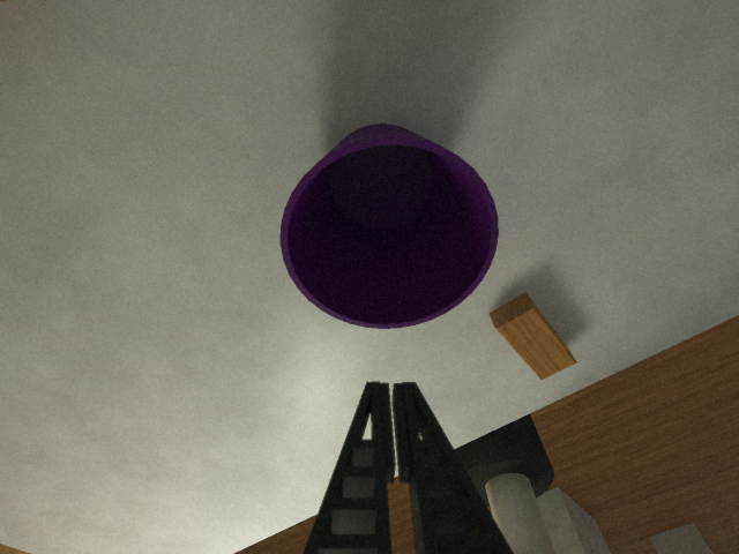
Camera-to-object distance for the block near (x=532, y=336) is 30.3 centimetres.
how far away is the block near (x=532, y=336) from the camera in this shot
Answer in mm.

303 millimeters

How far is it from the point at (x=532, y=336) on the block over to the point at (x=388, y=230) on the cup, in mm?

about 139 millimeters

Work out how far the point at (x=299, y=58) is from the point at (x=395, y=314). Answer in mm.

about 144 millimeters

